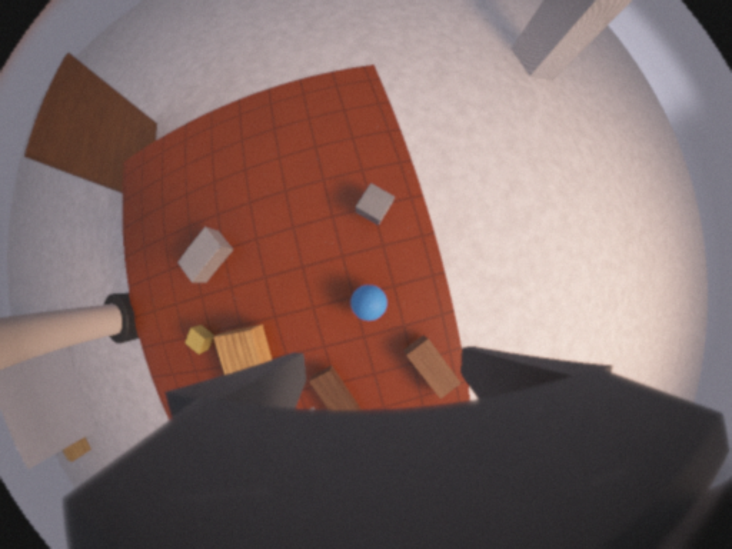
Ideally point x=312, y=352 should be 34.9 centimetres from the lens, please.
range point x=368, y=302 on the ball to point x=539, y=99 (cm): 177.3
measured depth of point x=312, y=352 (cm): 32.7
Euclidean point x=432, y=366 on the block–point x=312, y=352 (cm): 15.7
